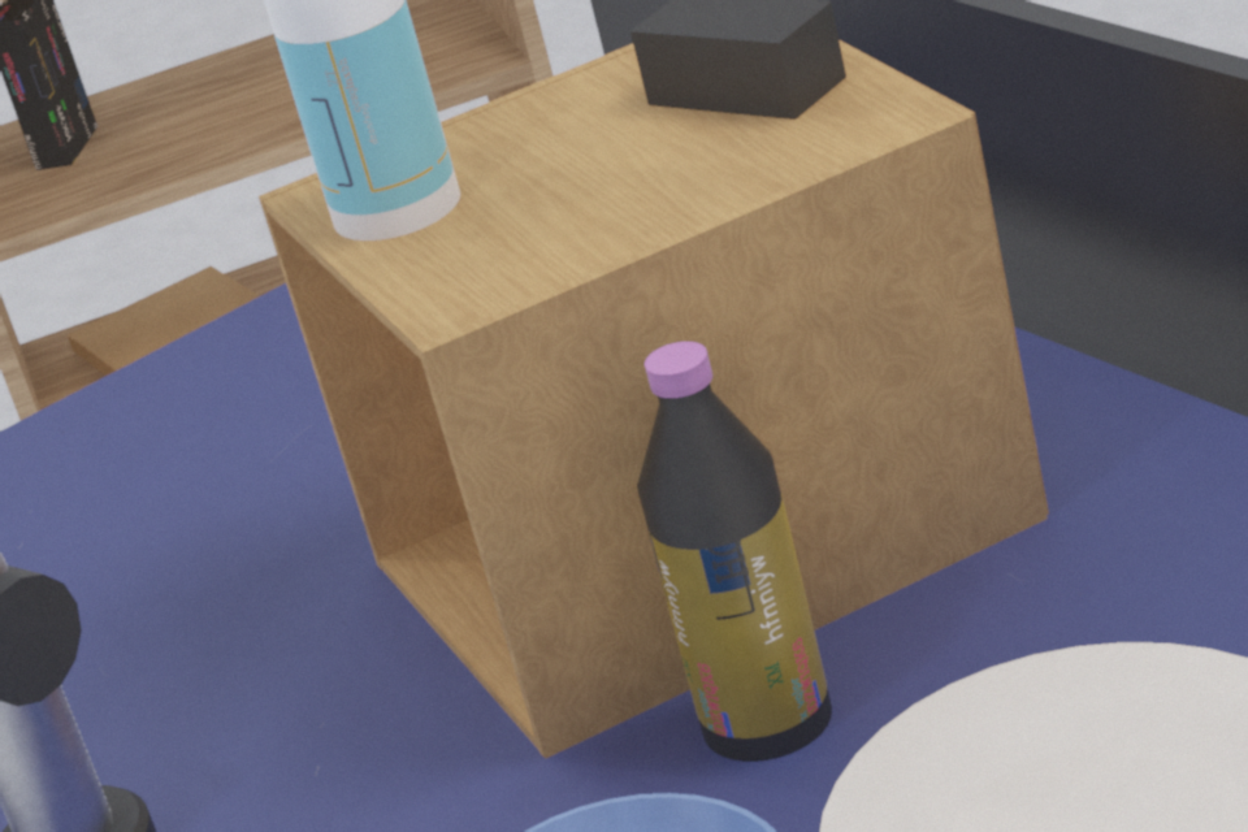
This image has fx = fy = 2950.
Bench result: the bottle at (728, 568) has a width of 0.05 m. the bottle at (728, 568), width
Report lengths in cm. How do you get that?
Physical size = 5.0 cm (from the question)
Answer: 5.0 cm
